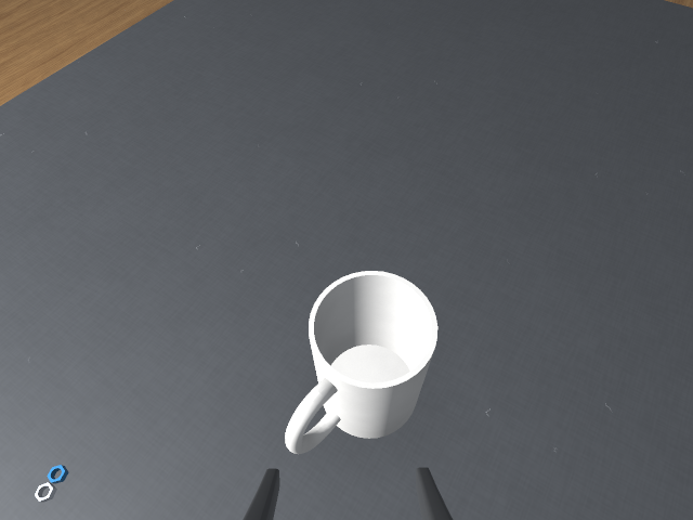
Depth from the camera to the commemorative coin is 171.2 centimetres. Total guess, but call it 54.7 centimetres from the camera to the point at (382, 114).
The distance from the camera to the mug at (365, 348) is 35.3 centimetres.
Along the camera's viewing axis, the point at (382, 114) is 51.1 centimetres out.
